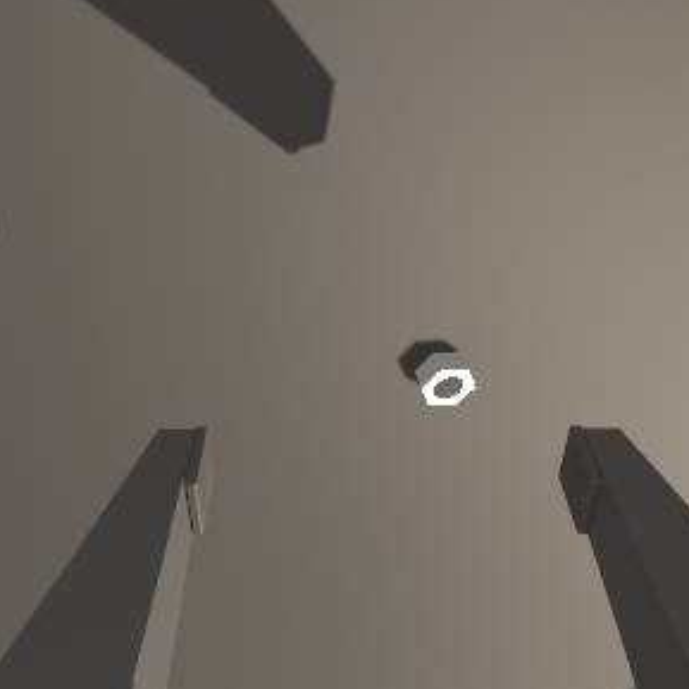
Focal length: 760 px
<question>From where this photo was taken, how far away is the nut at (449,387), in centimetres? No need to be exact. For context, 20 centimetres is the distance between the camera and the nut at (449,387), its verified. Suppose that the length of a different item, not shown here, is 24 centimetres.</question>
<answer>20 centimetres</answer>
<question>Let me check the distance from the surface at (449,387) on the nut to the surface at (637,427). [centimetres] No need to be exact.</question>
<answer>7 centimetres</answer>
